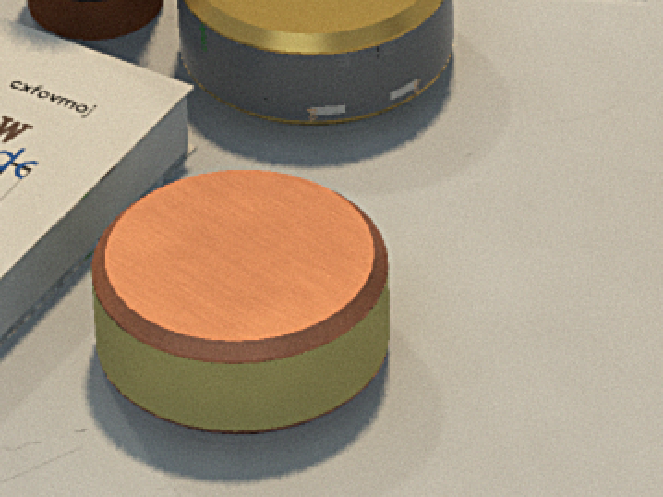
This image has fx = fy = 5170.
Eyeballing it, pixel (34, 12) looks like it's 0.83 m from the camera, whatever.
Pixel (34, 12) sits 1.62 m from the camera.
